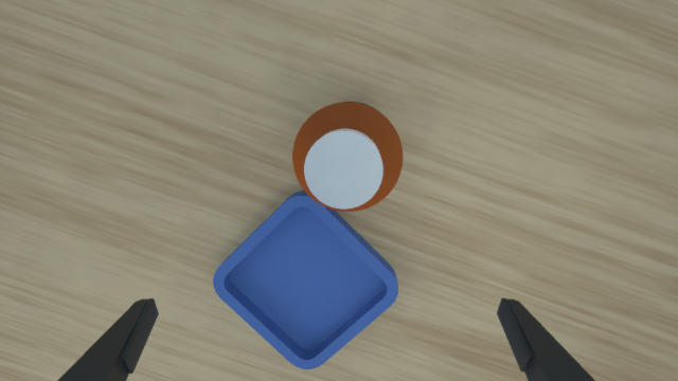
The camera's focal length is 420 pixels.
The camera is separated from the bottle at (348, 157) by 15.8 centimetres.
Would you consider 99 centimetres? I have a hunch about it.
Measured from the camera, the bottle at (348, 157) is 15.8 centimetres away.
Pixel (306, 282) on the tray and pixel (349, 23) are 17.2 centimetres apart.
